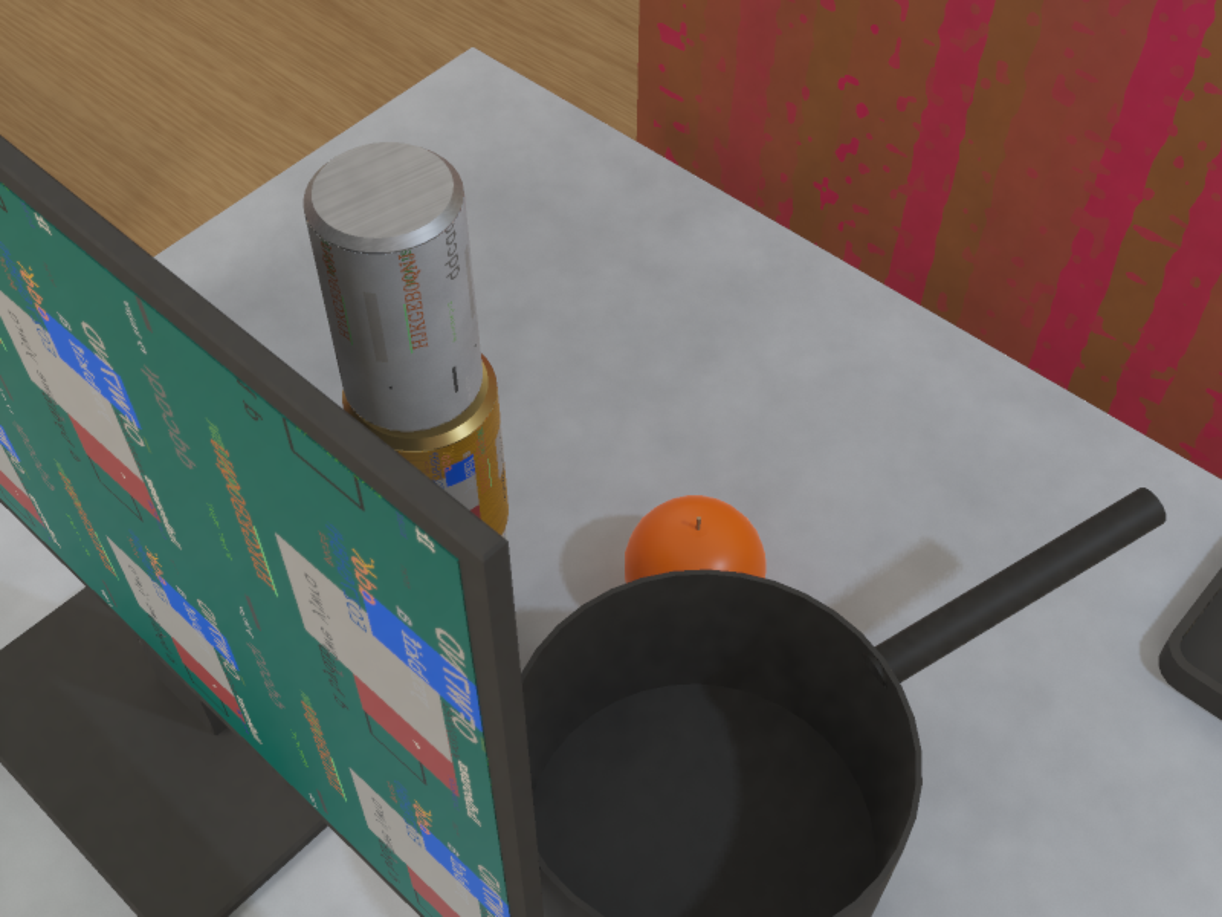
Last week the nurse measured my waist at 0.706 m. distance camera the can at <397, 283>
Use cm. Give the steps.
Physical span ≈ 6.3 cm
Edges: (325, 301), (471, 271)
Span in the image = √((471 - 325)² + (301 - 271)²) = 149 px
Focal length ≈ 1450 px
Distance = focal length × physical span / span in the image = 1450 × 6.3 / 149 = 61.3 cm
